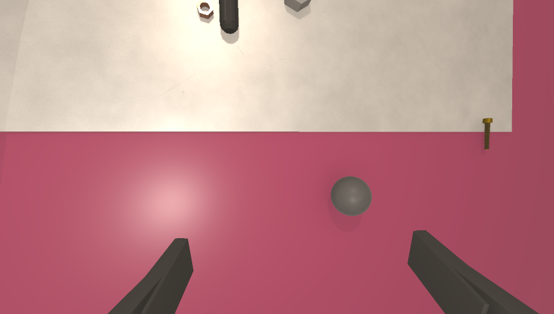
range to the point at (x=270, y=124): 22.5 cm
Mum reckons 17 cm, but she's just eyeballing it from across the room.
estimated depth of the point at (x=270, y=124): 22.5 cm
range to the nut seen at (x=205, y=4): 20.6 cm
